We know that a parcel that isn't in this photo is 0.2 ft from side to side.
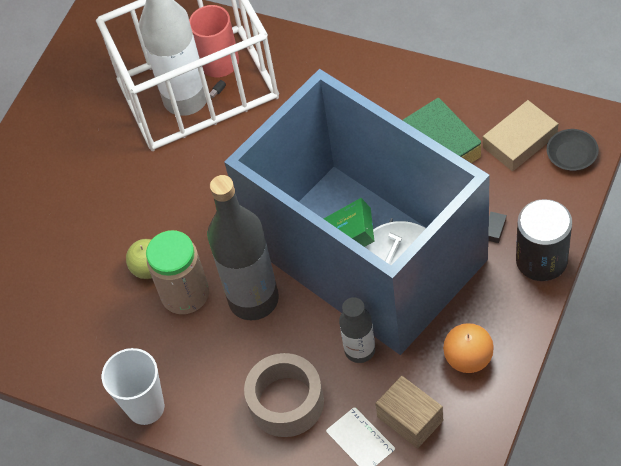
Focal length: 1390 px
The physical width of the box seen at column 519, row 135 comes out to 0.2 ft.
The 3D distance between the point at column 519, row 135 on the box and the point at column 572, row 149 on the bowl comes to 0.3 ft.
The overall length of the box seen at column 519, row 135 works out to 0.3 ft.
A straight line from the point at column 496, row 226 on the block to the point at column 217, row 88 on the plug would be 1.7 ft long.
